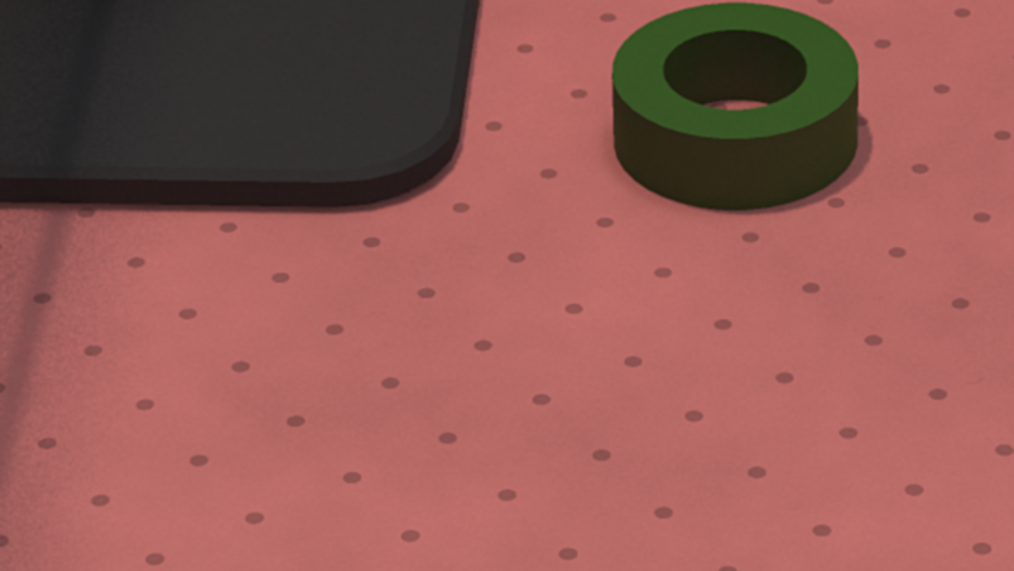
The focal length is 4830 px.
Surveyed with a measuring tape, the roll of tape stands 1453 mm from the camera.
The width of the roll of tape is 74 mm.
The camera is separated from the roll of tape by 1453 mm.
